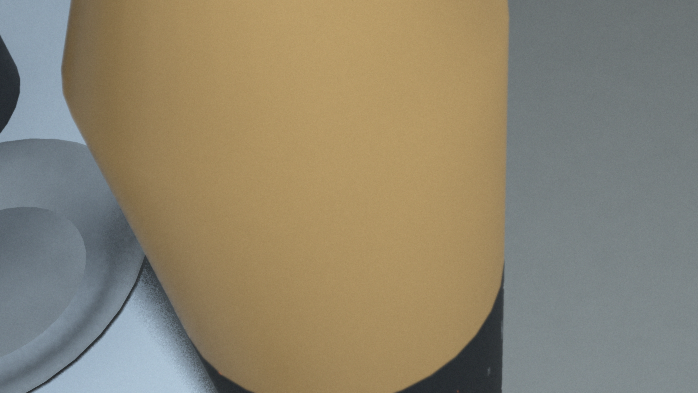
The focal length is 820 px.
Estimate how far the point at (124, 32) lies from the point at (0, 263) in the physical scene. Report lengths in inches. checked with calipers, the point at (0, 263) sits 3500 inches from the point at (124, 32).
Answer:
I think there's been a mix-up: it looks like 13.5 inches, not 3500 inches.
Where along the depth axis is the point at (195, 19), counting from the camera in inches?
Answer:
4.9 inches
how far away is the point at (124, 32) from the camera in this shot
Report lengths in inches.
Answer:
5.2 inches
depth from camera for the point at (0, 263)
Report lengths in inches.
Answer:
17.1 inches
